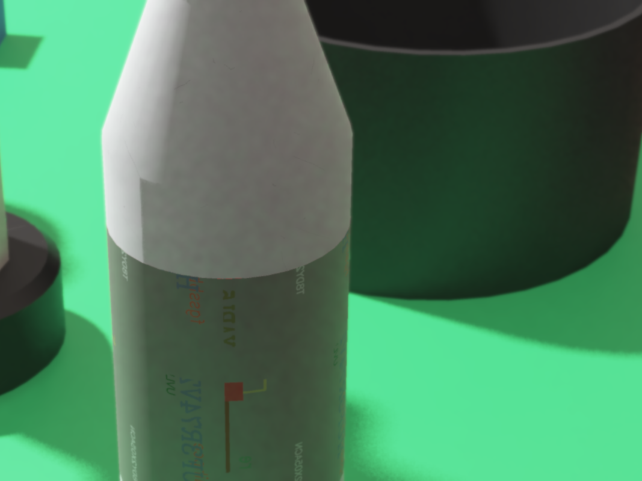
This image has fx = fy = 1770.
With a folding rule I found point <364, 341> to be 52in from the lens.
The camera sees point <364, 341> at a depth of 52in.
